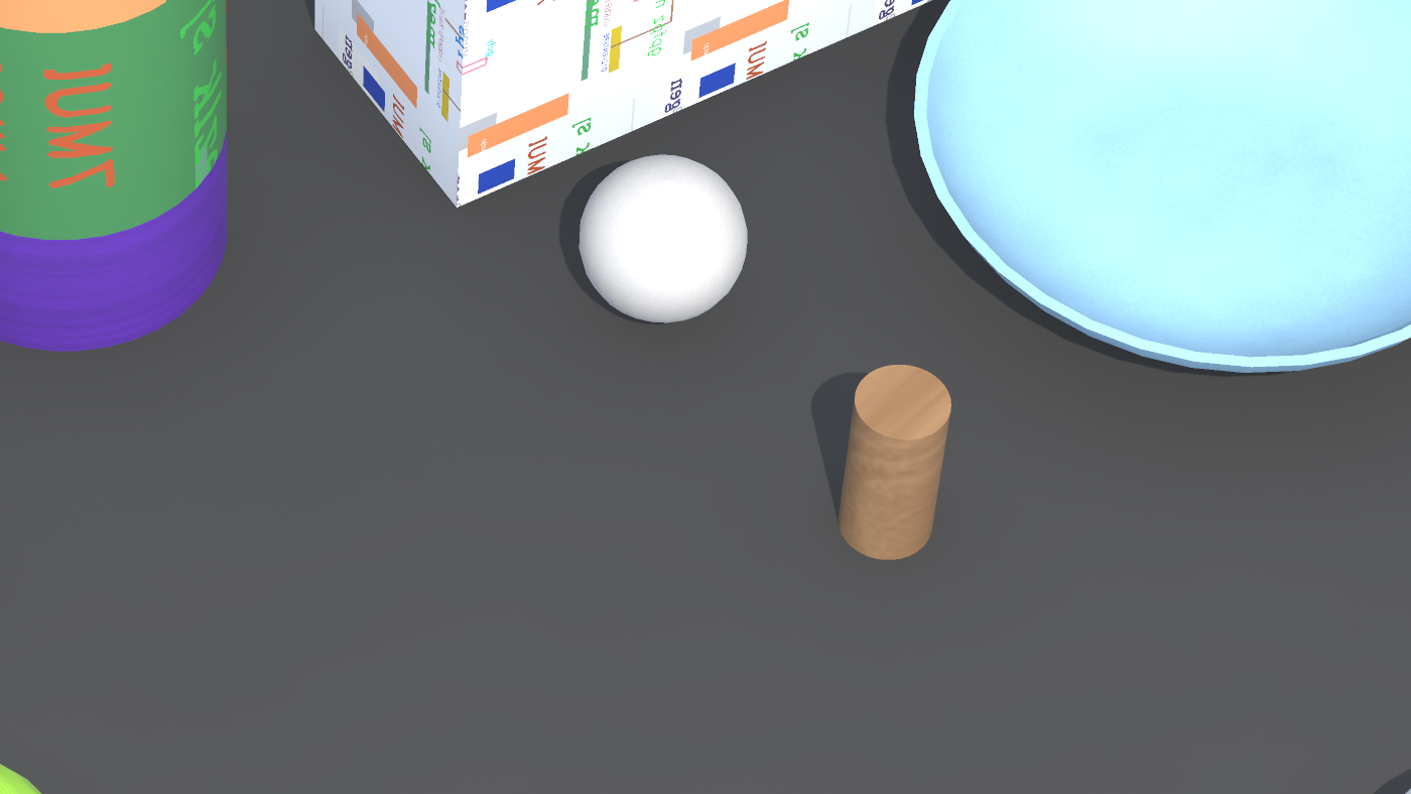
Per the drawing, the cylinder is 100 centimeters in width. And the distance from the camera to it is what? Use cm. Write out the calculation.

100 centimeters can't be right, so I'll go by the picture.
Physical span ≈ 2.1 cm
Edge pixels: (847, 455), (941, 469)
Span in pixels = √((941 − 847)² + (469 − 455)²) = 95 px
Focal length ≈ 5290 px
Depth = focal length × physical span ÷ span in pixels = 5290 × 2.1 ÷ 95 = 116.9 cm
